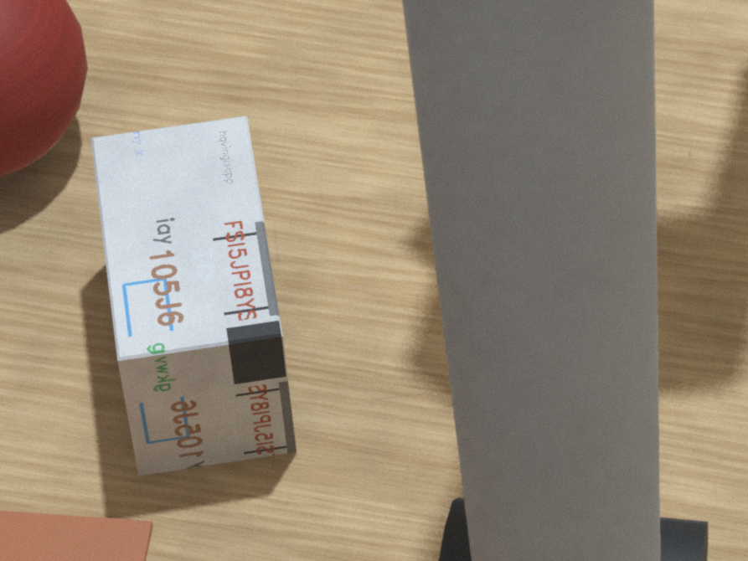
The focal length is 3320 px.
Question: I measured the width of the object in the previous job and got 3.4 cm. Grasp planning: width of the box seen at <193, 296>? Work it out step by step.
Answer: Distance ≈ 101.9 cm
Endpoints: (111, 307), (273, 284)
Span in the image = √((273 - 111)² + (307 - 284)²) = 164 px
Physical span = distance · span in the image / focal length = 101.9 · 164 / 3320 = 5.0 cm
